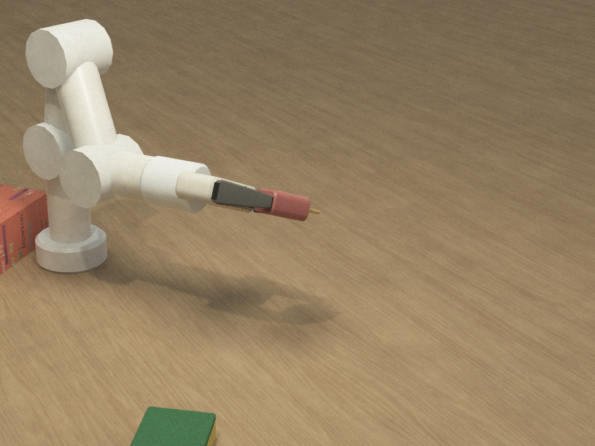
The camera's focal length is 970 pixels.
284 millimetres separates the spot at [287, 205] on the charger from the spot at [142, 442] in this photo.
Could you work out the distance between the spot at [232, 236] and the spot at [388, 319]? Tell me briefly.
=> It comes to 295 millimetres.
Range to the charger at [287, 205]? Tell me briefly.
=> 1000 millimetres from the camera.
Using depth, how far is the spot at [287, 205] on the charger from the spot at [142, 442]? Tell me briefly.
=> No need to estimate: it's 284 millimetres.
